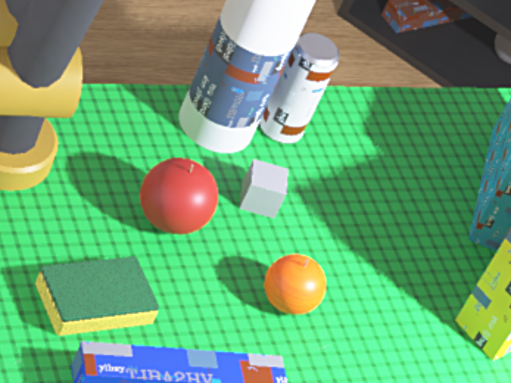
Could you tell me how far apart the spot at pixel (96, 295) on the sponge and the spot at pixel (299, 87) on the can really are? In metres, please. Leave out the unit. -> 0.38
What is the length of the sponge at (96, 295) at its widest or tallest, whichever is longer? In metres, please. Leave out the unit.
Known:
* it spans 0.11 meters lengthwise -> 0.11
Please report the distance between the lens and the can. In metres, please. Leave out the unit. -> 2.19
